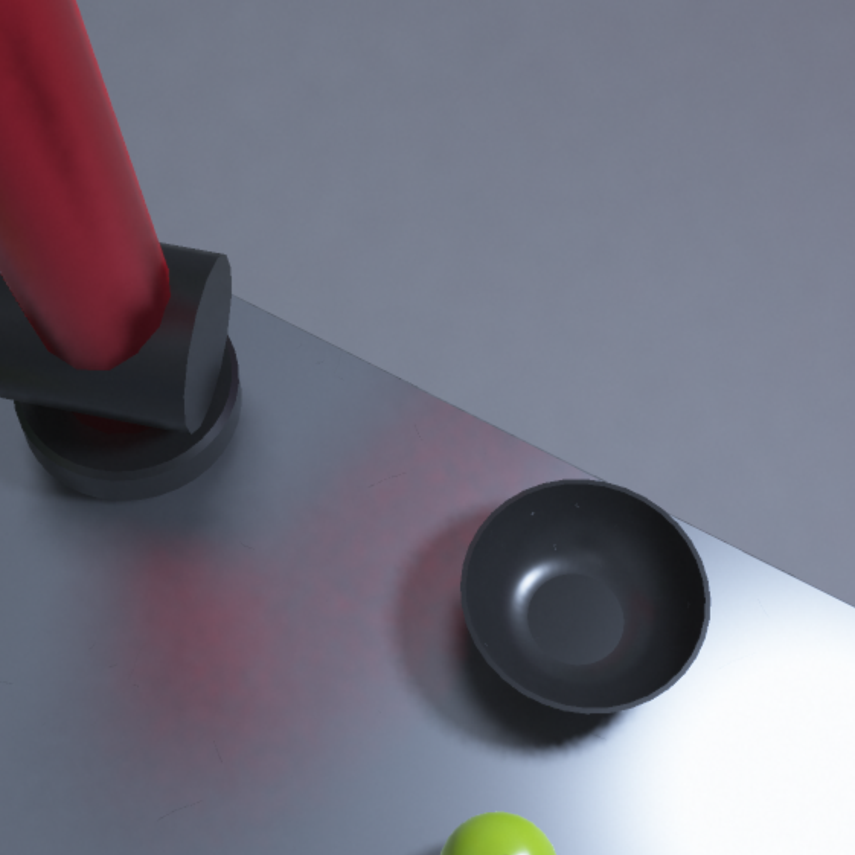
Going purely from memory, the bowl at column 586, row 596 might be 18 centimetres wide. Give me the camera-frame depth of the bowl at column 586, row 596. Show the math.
True size: about 13.8 cm
Opposite edges: (461, 595), (709, 595)
Apparent size = 709 - 461 = 248 px
Focal length: about 1570 px
Depth = focal length * true size / apparent size = 1570 * 13.8 / 248 = 87.4 cm
